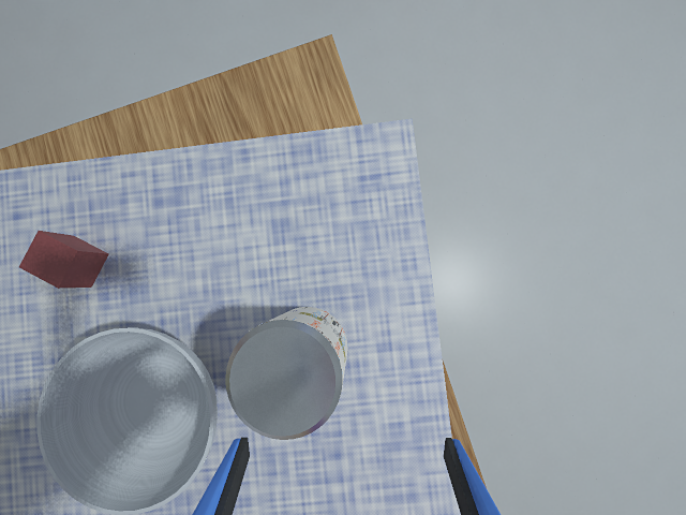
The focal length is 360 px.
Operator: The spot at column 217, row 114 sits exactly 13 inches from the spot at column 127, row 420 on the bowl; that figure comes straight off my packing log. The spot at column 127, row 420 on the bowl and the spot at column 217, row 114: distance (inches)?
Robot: 13 inches
